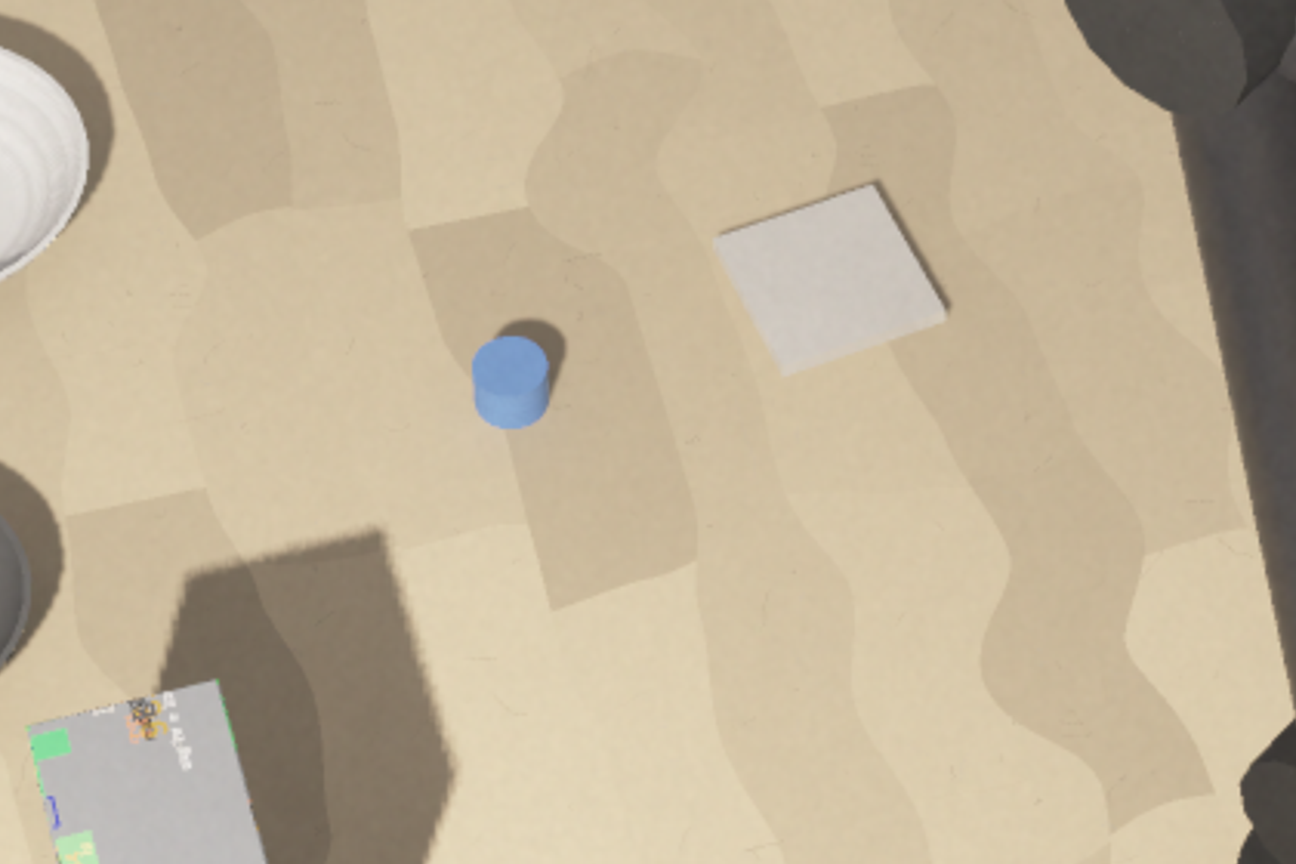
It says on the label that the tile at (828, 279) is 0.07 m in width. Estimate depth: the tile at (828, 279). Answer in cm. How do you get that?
Actual span ≈ 7.0 cm (given)
Edges: (747, 307), (908, 252)
Span in pixels = √((908 − 747)² + (307 − 252)²) = 170 px
Focal length ≈ 4660 px
Distance = focal length × actual span / span in pixels = 4660 × 7.0 / 170 = 191.9 cm
